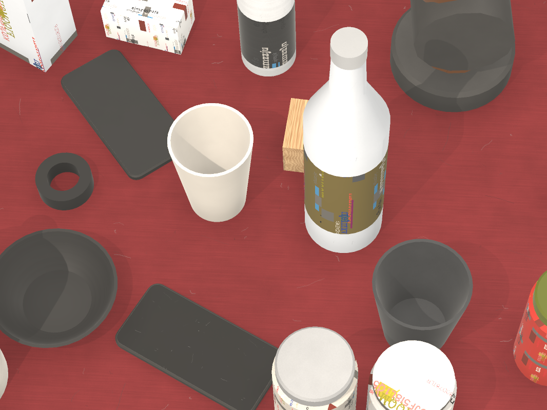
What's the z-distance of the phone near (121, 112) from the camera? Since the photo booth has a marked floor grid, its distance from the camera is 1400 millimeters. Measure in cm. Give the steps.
Distance ≈ 140.0 cm (your figure)
So the depth is 140.0 cm.
